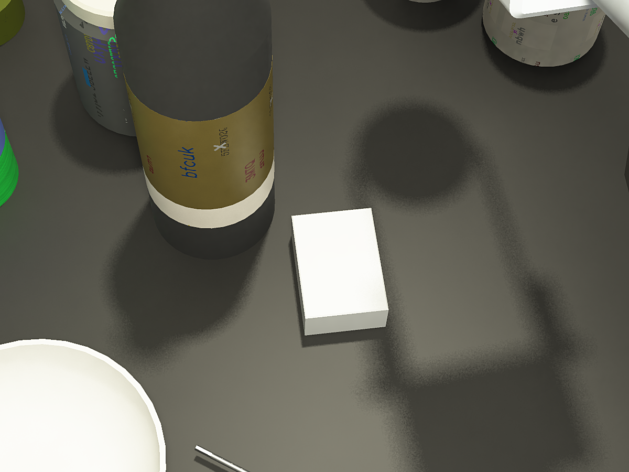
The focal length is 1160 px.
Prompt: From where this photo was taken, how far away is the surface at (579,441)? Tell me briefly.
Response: 65.6cm, roughly.

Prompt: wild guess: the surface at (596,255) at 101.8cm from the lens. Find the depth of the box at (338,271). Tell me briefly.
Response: Close to 67.5cm.

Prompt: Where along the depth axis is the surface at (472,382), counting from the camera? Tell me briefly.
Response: Close to 67.2cm.

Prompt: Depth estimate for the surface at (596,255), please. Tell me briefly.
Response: That's 71.2cm.

